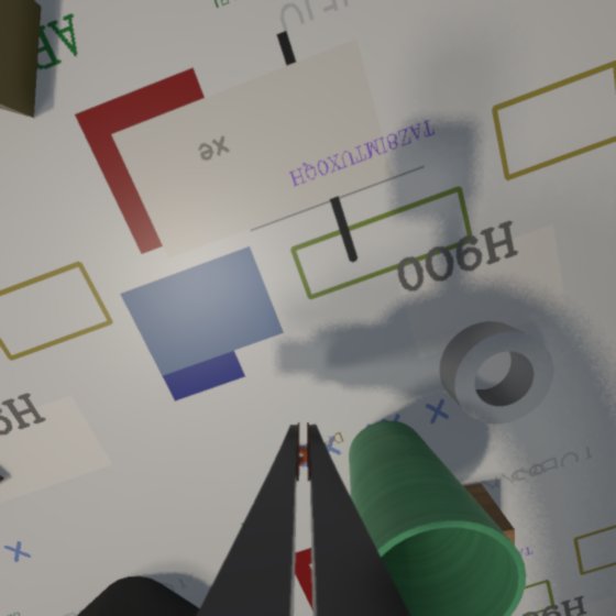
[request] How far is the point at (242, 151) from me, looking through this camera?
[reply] Approximately 160 mm.
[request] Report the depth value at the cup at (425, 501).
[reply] Approximately 130 mm.
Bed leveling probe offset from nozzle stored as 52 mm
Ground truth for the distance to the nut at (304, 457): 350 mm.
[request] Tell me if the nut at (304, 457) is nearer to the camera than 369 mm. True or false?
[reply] True.
